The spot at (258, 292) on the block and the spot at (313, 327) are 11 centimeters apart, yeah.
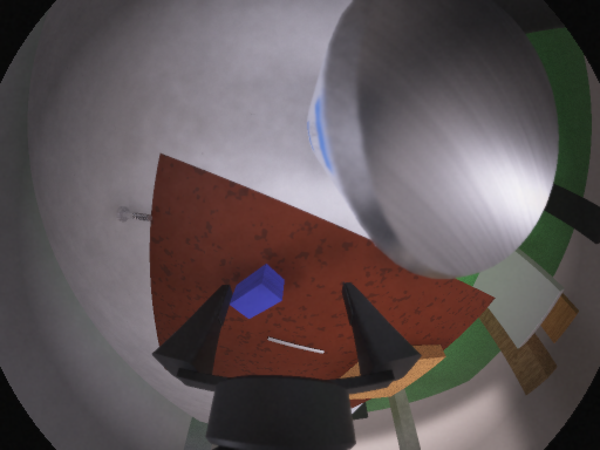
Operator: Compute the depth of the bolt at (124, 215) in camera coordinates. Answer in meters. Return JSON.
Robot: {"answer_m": 0.164}
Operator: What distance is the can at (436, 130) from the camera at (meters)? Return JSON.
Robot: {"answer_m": 0.029}
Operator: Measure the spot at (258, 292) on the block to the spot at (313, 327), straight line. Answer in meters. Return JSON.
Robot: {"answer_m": 0.11}
